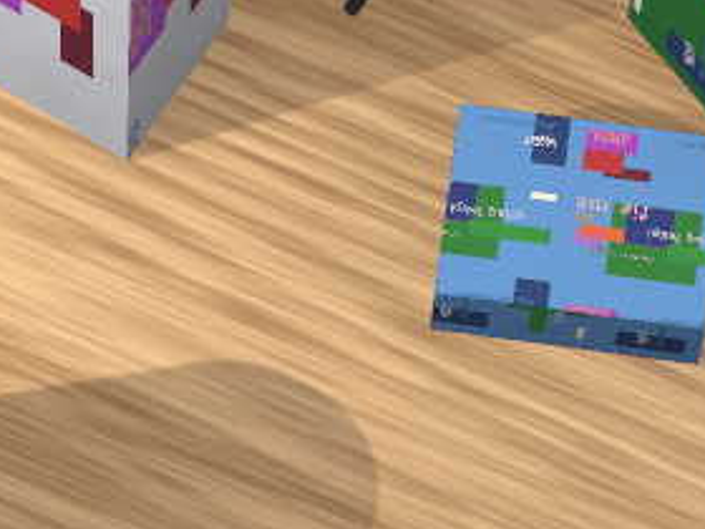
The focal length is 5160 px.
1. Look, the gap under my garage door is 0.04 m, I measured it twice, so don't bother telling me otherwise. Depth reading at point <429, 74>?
about 1.8 m
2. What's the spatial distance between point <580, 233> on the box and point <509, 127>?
about 0.05 m
